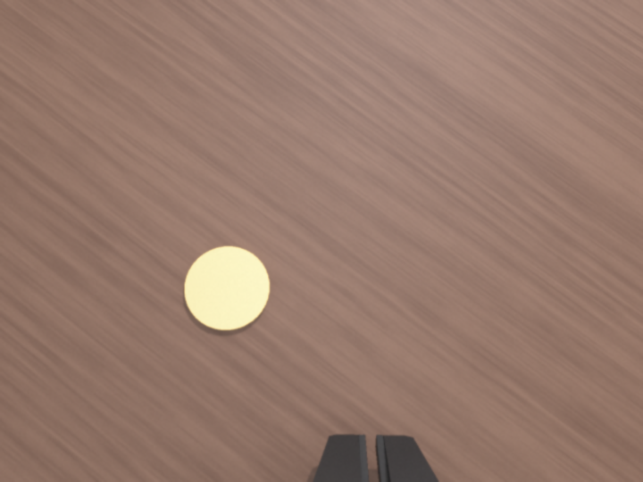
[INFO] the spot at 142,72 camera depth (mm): 151
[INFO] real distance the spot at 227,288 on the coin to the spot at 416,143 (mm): 76
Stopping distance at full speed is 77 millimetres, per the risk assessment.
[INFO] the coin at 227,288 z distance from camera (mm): 136
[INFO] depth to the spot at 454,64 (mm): 163
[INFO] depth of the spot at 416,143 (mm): 155
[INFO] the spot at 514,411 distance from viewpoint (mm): 137
